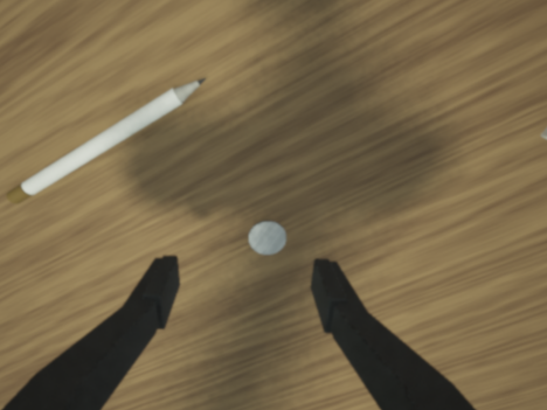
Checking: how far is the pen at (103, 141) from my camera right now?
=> 5 inches
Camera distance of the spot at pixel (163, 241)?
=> 6.2 inches
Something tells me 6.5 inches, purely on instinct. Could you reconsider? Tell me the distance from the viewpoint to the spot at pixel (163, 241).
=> 6.2 inches
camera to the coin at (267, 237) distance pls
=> 6.3 inches
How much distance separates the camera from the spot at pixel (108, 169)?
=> 5.5 inches
